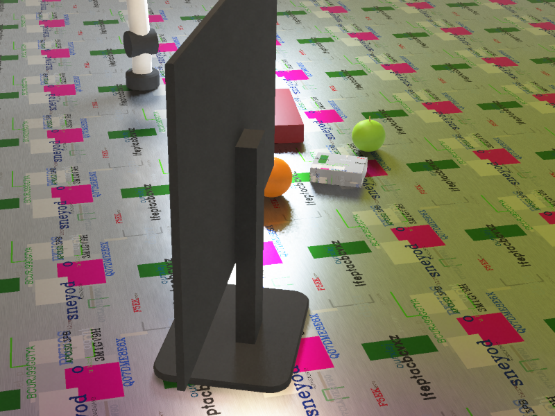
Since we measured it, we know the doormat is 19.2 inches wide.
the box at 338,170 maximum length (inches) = 3.7
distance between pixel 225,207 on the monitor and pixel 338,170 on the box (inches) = 23.3
